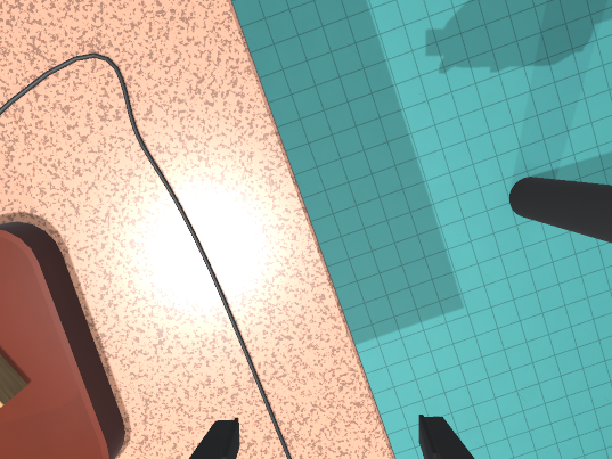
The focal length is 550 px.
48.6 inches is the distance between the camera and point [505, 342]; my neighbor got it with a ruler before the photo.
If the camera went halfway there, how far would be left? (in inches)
24.3 inches
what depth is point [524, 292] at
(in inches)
48 inches
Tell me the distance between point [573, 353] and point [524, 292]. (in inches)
7.5 inches
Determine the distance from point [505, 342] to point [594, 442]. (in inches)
13.3 inches
